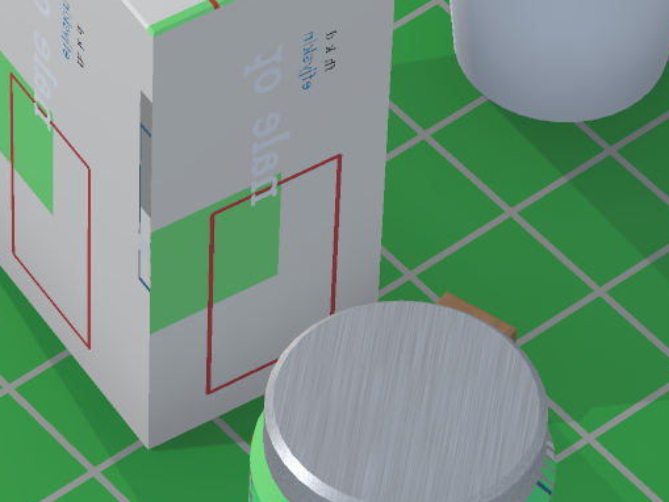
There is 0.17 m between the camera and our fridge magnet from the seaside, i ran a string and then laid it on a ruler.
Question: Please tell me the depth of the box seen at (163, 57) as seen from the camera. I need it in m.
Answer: 1.42 m

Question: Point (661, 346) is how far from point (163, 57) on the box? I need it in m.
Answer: 0.19 m

